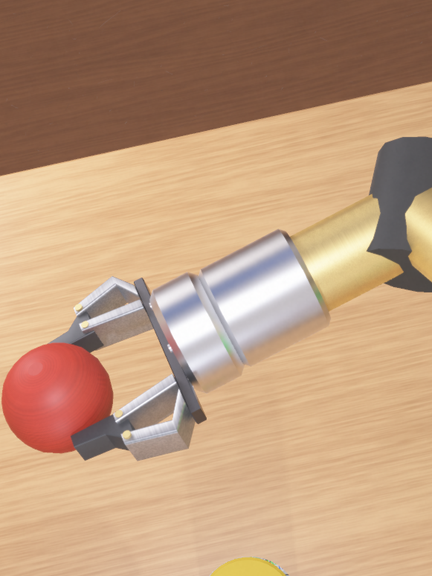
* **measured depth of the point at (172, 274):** 955 mm
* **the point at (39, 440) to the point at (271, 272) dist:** 153 mm
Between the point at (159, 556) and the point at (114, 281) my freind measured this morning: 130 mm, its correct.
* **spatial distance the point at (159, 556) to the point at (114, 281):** 130 mm
